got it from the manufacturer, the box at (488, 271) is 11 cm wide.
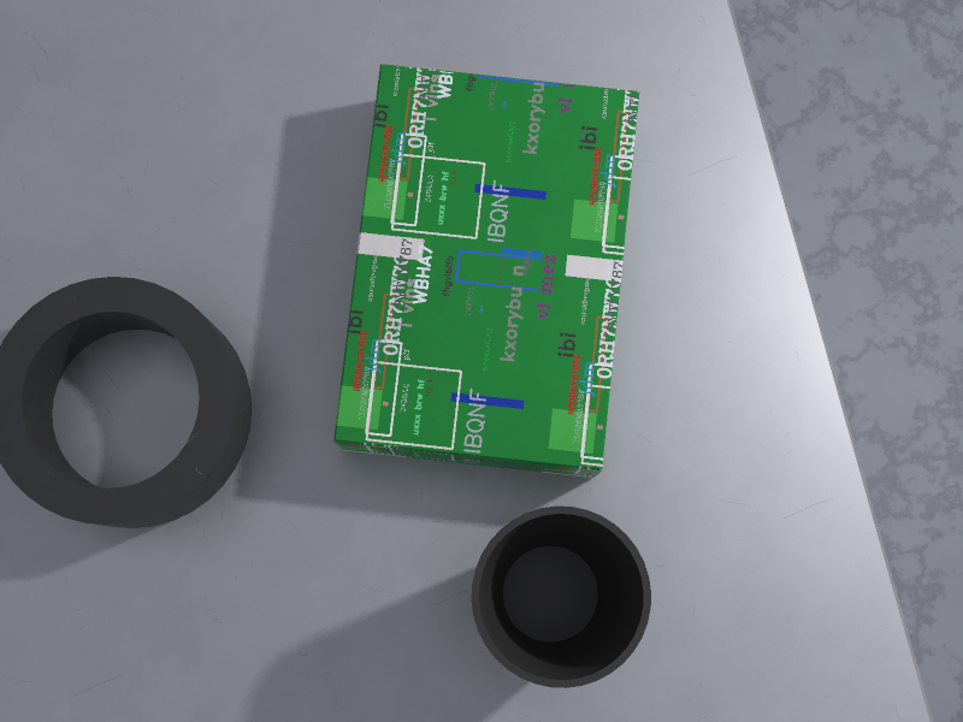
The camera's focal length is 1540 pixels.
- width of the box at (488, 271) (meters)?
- No need to estimate: it's 0.11 m.
